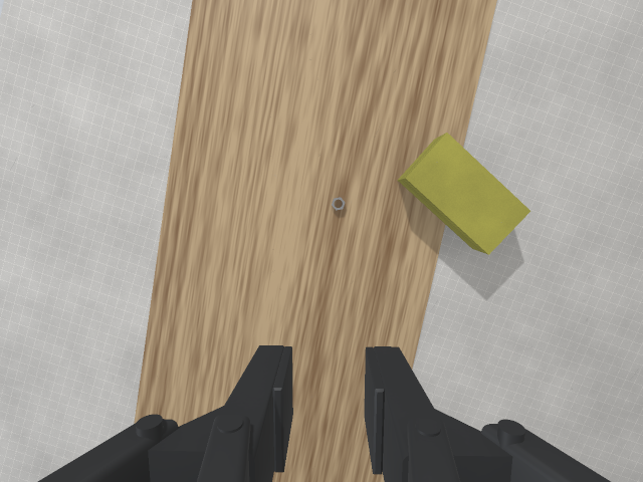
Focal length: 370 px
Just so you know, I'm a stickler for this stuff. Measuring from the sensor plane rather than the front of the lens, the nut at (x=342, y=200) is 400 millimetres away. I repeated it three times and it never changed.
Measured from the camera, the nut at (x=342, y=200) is 400 millimetres away.
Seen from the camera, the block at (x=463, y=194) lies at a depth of 362 millimetres.
